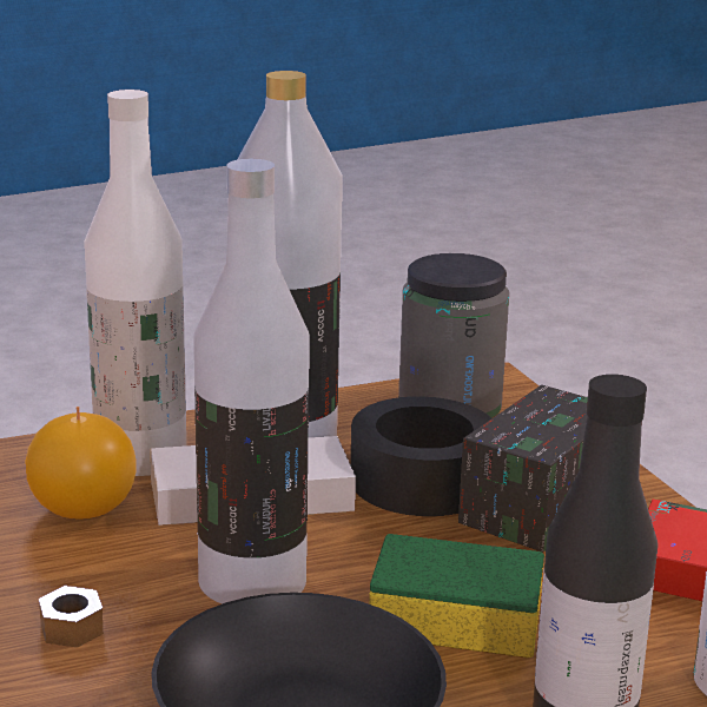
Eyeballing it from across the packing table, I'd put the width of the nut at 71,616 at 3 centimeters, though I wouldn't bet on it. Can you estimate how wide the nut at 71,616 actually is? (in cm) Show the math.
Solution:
Depth ~ 97.6 cm
Edges: (40, 619), (101, 615)
Size in pixels = sqrt((101 - 40)**2 + (619 - 615)**2) = 61 px
Focal length ~ 1490 px
Actual size = depth * size in pixels / focal length = 97.6 * 61 / 1490 = 4.0 cm
